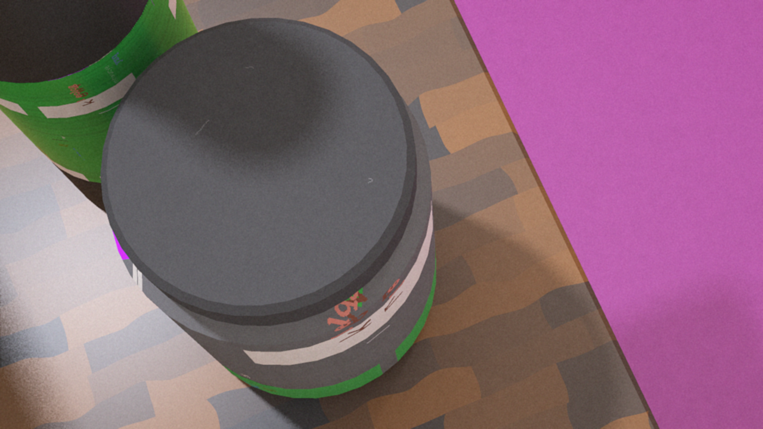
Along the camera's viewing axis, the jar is 27 cm out.
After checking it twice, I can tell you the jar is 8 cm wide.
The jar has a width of 8 cm.
